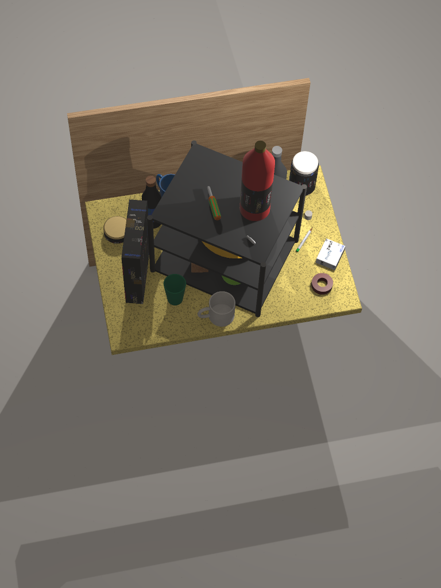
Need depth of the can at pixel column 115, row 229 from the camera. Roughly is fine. 12 ft
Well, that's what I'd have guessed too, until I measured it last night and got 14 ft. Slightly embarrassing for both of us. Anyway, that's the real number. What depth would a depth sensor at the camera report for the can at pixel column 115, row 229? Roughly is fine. 14 ft
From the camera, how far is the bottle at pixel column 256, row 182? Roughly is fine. 12 ft
